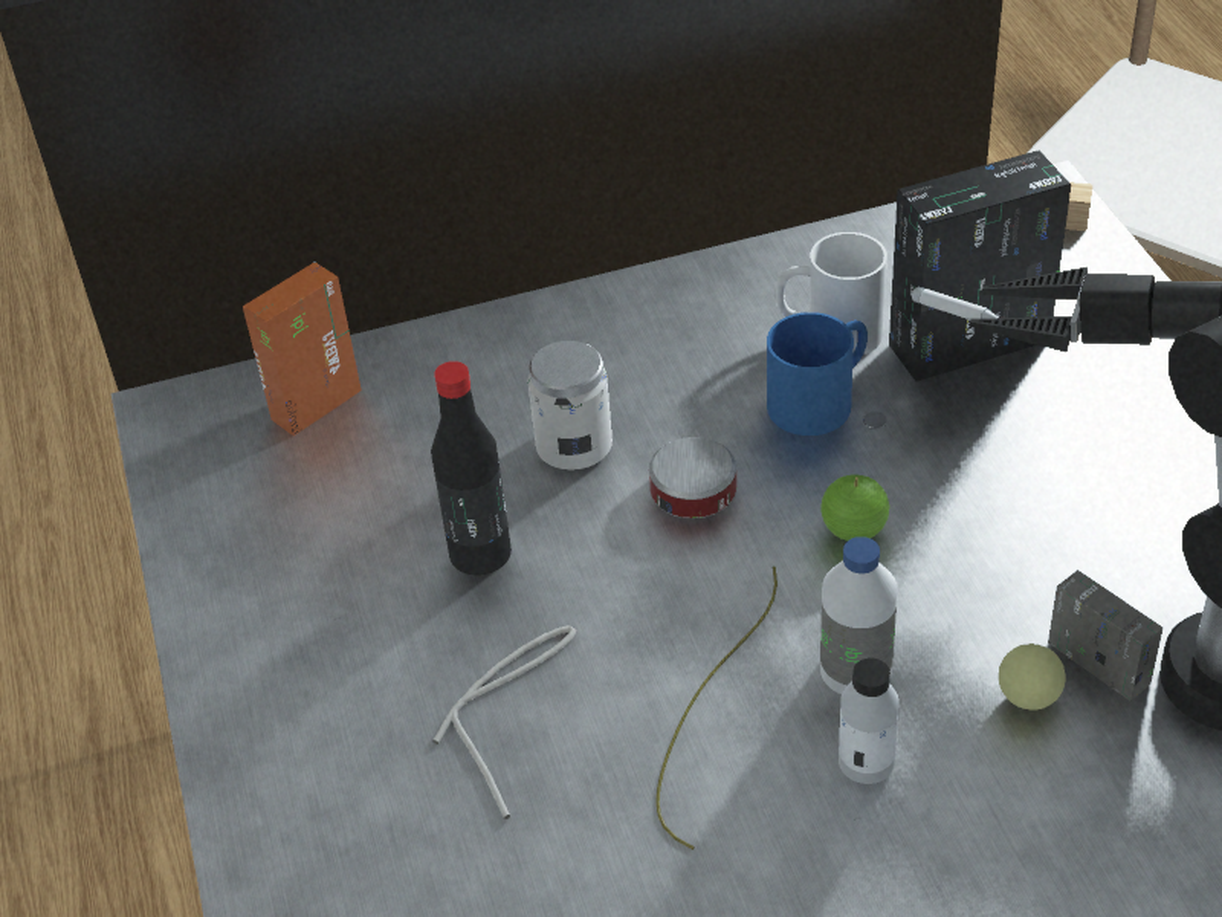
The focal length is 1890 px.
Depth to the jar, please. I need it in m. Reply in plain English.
The camera is separated from the jar by 1.82 meters.
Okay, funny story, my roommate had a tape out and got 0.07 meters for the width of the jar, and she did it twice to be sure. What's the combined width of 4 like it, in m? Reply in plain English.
It works out to 0.28 meters.
